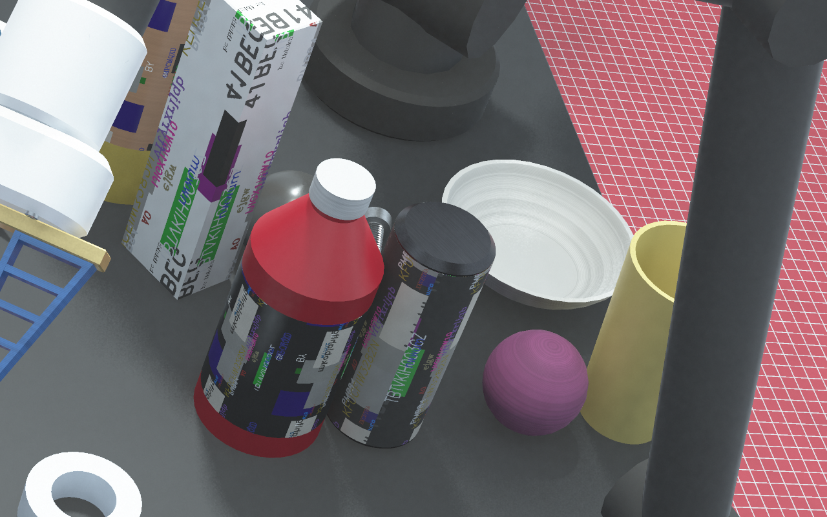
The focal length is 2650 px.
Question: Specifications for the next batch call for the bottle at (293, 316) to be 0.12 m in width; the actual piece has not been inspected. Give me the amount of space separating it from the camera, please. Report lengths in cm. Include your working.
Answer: True span ~ 6.8 cm
Opposite edges: (233, 282), (360, 330)
Span in the image = sqrt((360 - 233)**2 + (330 - 282)**2) = 136 px
Distance from the camera = focal length * true span / span in the image = 2650 * 6.8 / 136 = 132.5 cm
